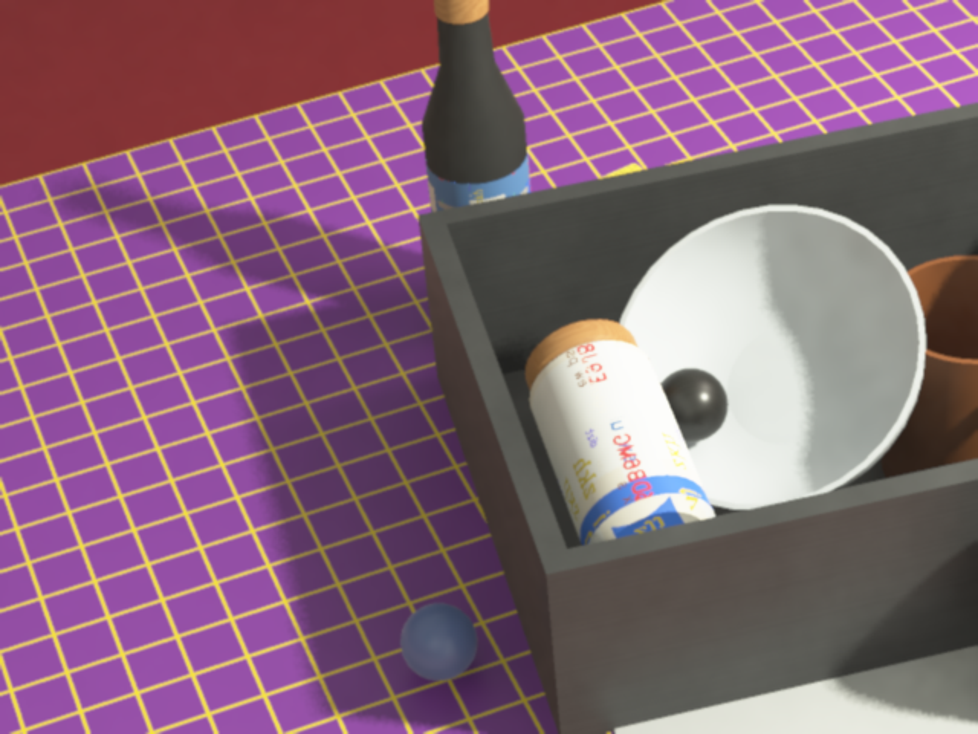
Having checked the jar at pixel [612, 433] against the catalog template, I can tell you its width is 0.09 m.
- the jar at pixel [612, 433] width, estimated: 0.09 m
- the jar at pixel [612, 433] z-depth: 1.7 m
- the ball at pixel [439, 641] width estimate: 0.05 m
